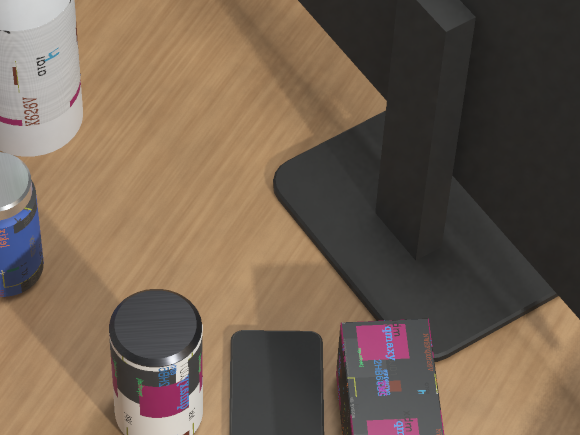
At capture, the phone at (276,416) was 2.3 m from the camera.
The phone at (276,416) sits 2.3 m from the camera.
